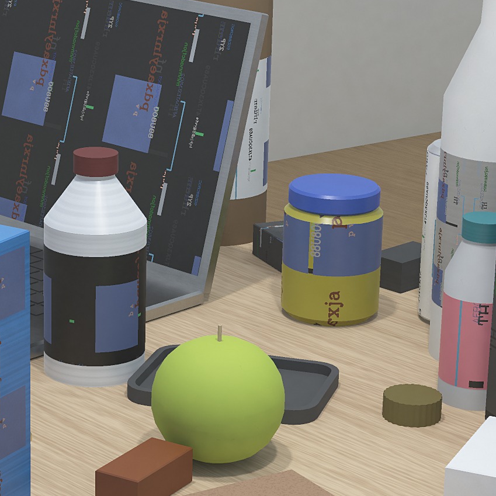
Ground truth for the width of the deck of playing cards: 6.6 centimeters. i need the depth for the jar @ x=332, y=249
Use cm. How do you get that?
Real span ≈ 7.2 cm
Opposite edges: (282, 247), (381, 252)
Span in the image = √((381 − 282)² + (252 − 247)²) = 99 px
Focal length ≈ 1960 px
Distance = focal length × real span ÷ span in the image = 1960 × 7.2 ÷ 99 = 142.5 cm
